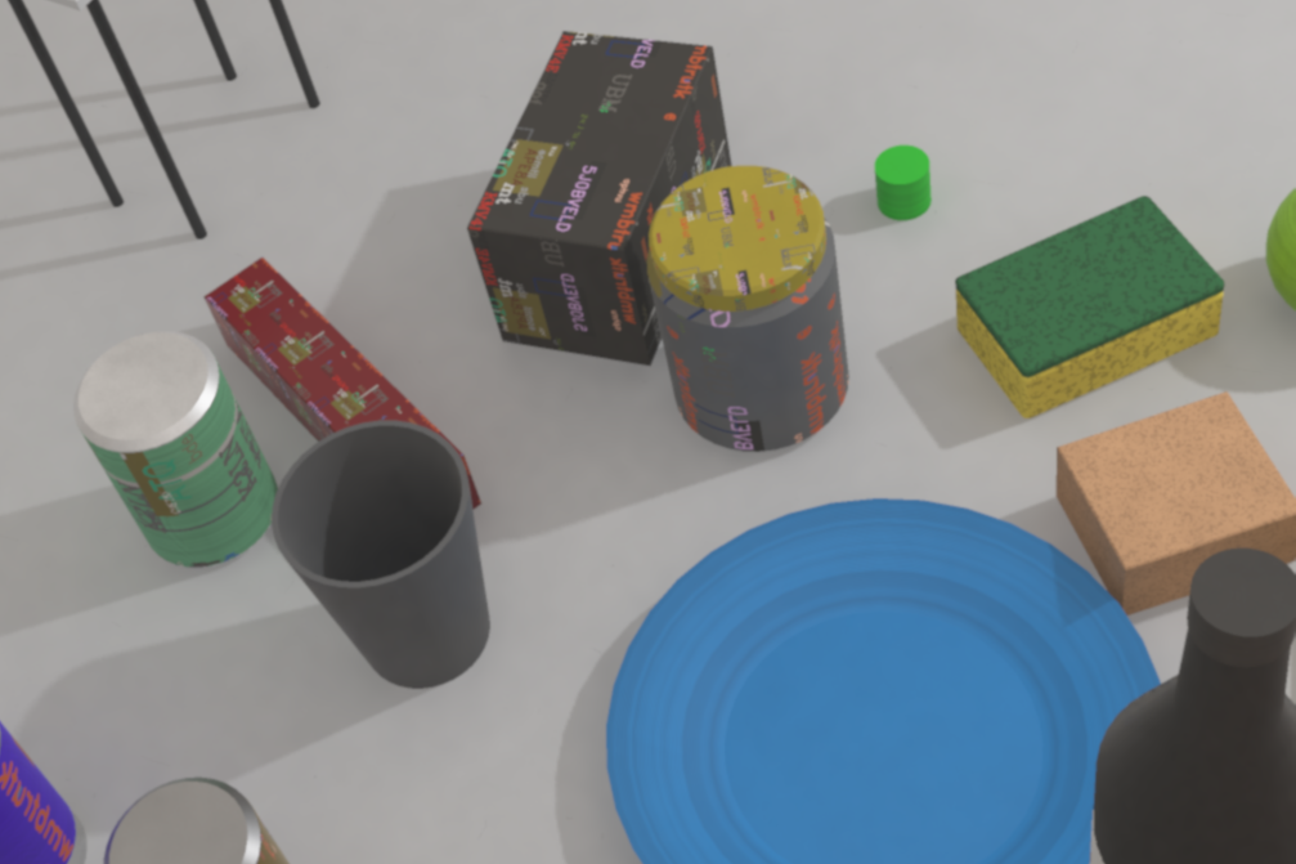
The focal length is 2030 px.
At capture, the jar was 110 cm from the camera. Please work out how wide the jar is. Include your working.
Distance from the camera ≈ 110.0 cm, as given
Endpoints: (658, 318), (839, 298)
Apparent size = √((839 − 658)² + (318 − 298)²) = 182 px
Actual size = distance from the camera × apparent size / focal length = 110.0 × 182 / 2030 = 9.9 cm
